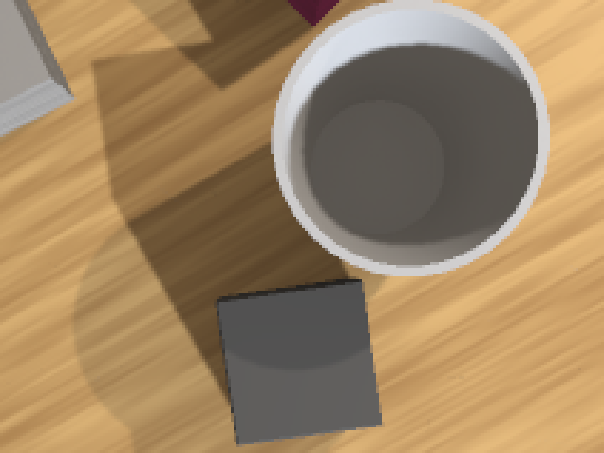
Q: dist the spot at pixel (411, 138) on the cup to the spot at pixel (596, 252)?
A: ~0.081 metres
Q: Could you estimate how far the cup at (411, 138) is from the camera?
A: ~0.402 metres
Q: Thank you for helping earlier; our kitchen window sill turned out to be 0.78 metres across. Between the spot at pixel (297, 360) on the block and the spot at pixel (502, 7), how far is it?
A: ~0.156 metres
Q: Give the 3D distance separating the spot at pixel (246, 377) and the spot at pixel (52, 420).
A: ~0.093 metres
